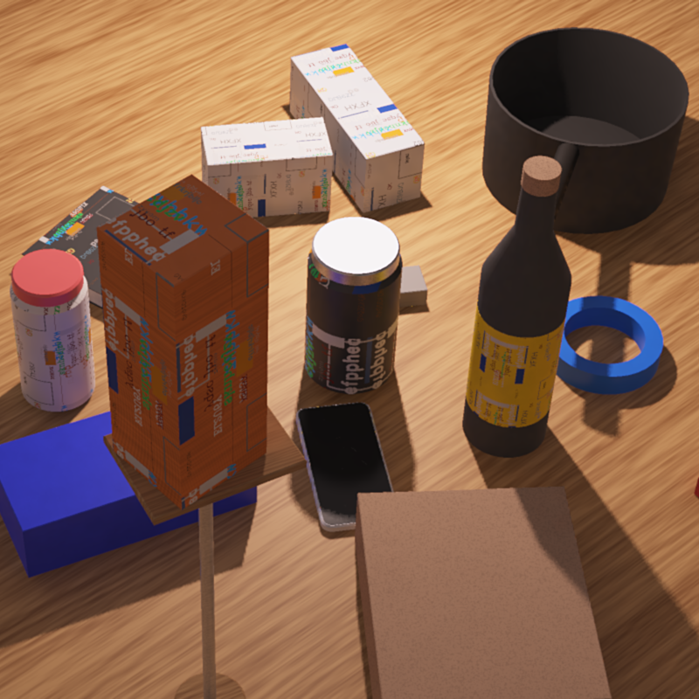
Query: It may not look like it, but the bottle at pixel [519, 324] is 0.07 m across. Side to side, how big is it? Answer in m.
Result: The span of the bottle at pixel [519, 324] from edge to edge is 0.07 m.
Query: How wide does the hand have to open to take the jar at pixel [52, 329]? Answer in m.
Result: In reality, the jar at pixel [52, 329] is 0.06 m wide.
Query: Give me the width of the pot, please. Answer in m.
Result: The true width of the pot is 0.18 m.
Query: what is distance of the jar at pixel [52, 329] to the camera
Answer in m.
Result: Measured from the camera, the jar at pixel [52, 329] is 1.48 m away.
